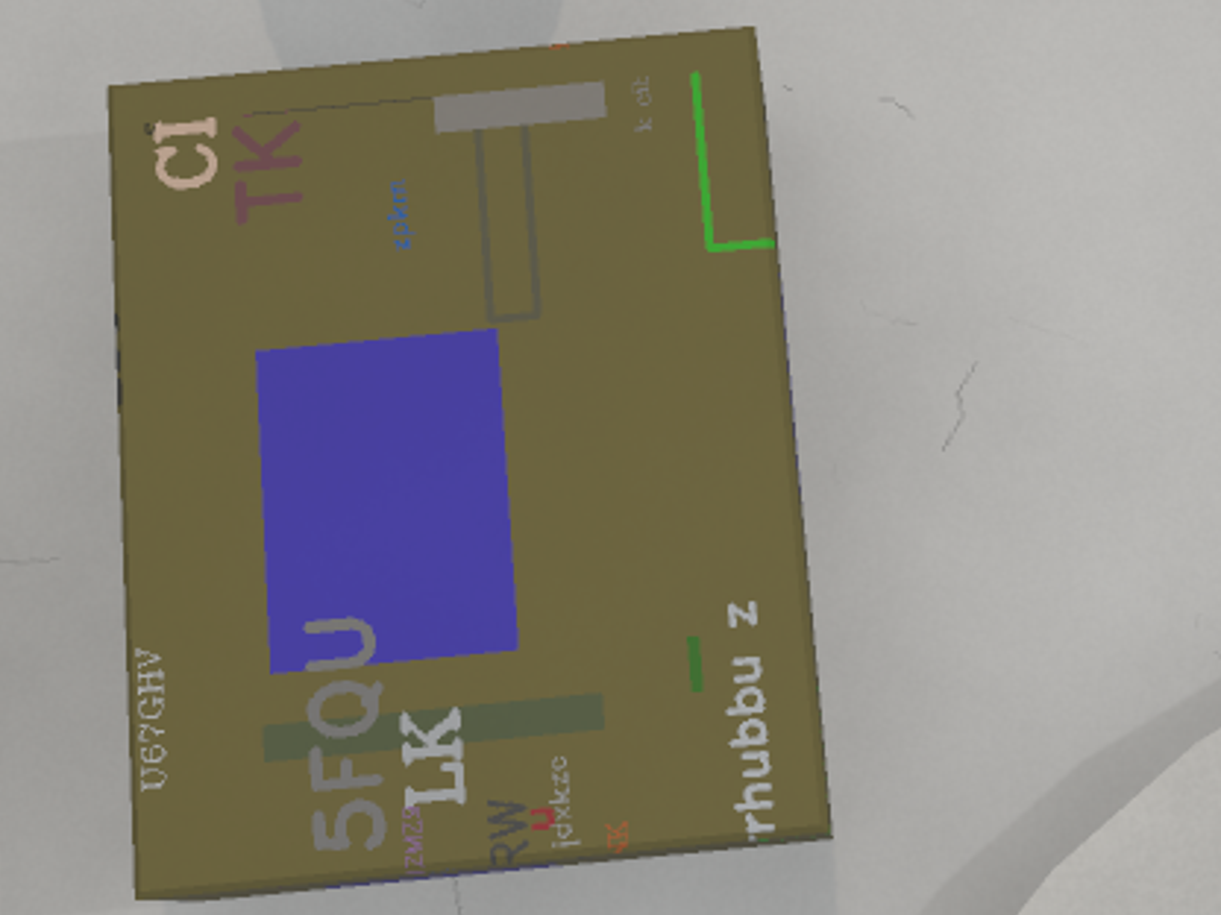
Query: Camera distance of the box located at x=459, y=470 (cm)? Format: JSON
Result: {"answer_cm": 27}
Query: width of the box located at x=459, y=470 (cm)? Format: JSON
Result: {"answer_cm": 7.1}
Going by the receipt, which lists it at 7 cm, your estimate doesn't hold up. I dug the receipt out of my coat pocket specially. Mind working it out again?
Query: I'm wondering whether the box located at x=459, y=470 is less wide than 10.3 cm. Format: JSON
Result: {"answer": true}
